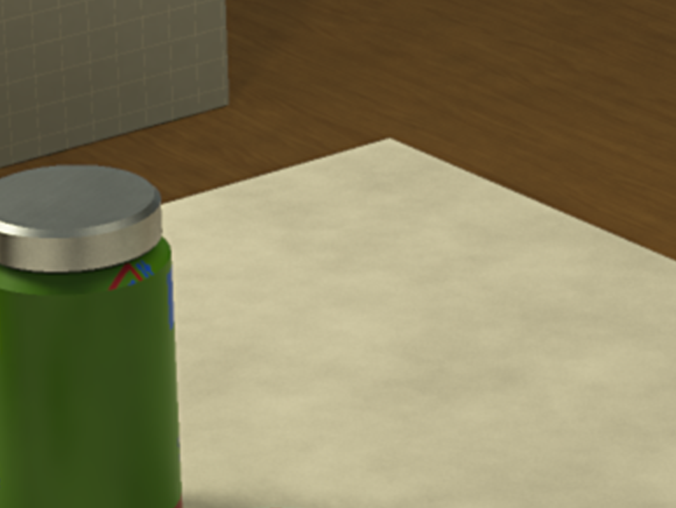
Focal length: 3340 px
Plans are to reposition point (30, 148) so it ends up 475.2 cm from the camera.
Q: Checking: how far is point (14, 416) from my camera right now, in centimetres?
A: 105 cm
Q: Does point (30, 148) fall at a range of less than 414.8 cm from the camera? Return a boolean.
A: true
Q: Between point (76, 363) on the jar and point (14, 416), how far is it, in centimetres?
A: 2.9 cm
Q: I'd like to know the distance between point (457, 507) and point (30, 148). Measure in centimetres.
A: 233.8 cm
